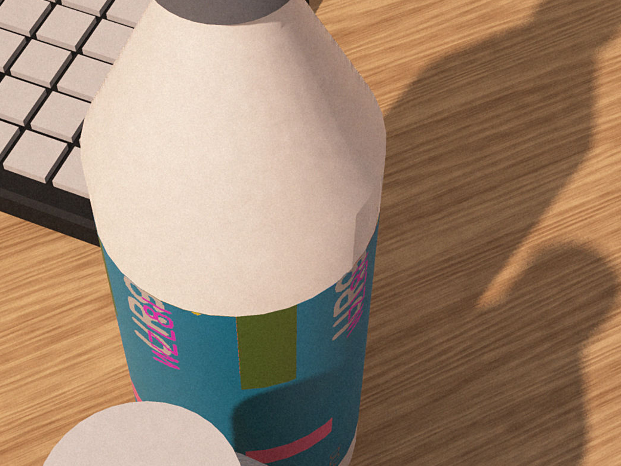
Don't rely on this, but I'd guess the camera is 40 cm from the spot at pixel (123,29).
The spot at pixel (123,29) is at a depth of 45.6 cm.
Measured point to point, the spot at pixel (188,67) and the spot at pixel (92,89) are 21.9 cm apart.
